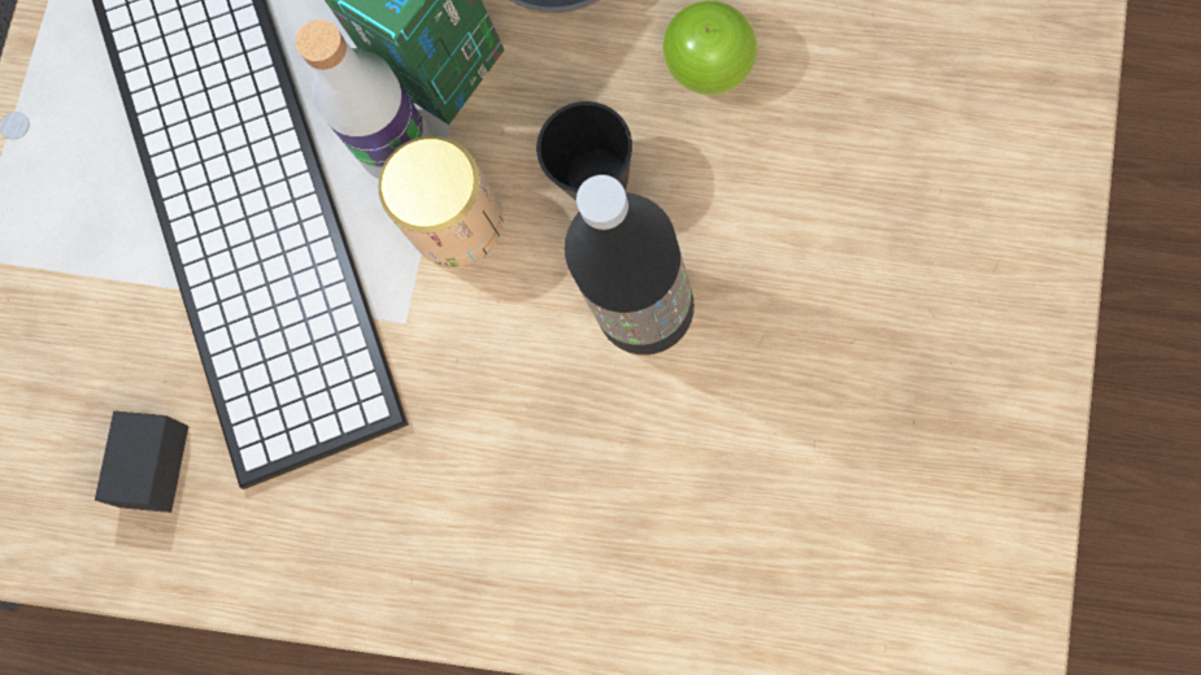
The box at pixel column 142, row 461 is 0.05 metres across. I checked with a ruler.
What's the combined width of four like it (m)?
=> 0.2 metres
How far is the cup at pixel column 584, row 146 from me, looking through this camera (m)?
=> 1.29 metres
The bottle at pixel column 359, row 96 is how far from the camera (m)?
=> 1.15 metres
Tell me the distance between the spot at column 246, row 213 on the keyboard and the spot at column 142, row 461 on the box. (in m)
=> 0.19 metres
